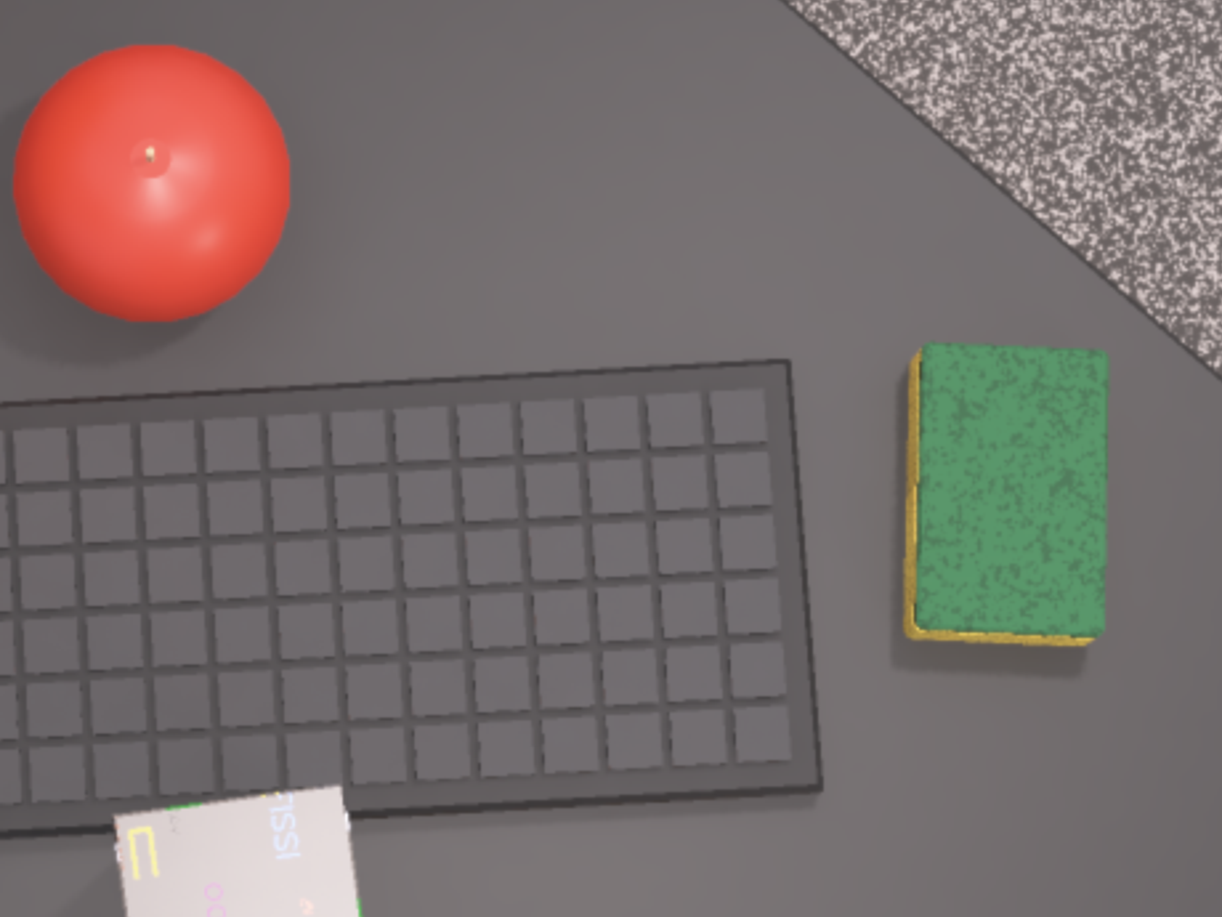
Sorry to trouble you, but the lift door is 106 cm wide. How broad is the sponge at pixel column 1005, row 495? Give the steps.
Depth ≈ 156.4 cm
Opposite edges: (906, 492), (1105, 496)
Apparent size = √((1105 - 906)² + (496 - 492)²) = 199 px
Focal length ≈ 5290 px
Real size = depth × apparent size / focal length = 156.4 × 199 / 5290 = 5.9 cm
